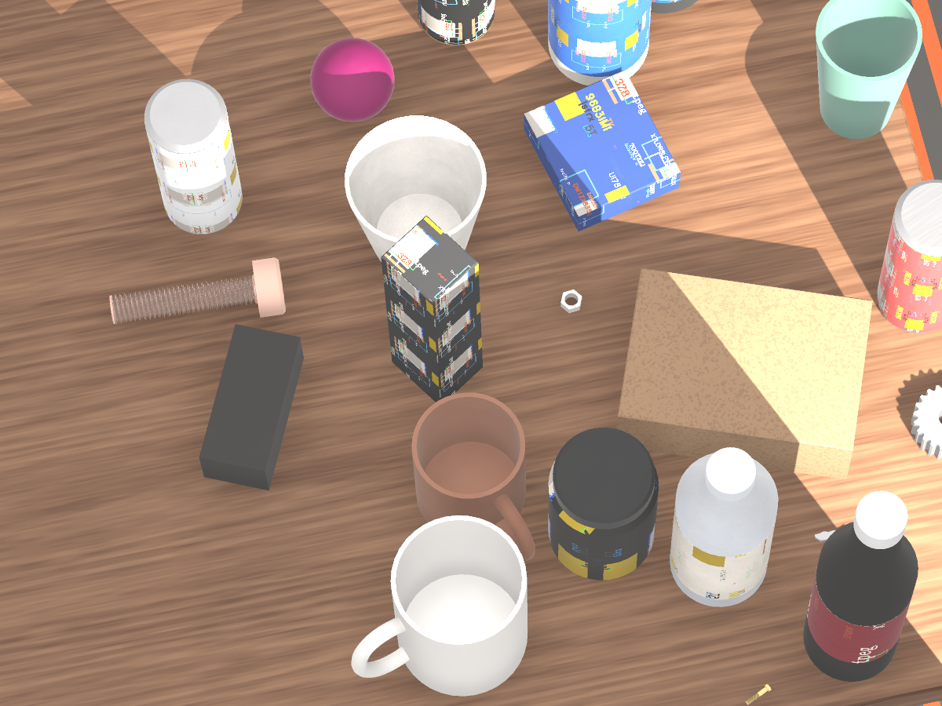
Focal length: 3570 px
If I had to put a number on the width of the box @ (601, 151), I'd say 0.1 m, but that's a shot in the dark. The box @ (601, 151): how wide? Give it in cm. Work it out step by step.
Depth ≈ 238.9 cm
Edges: (549, 177), (653, 122)
Span in the image = √((653 − 549)² + (177 − 122)²) = 118 px
True span = depth × span in the image ÷ focal length = 238.9 × 118 ÷ 3570 = 7.9 cm
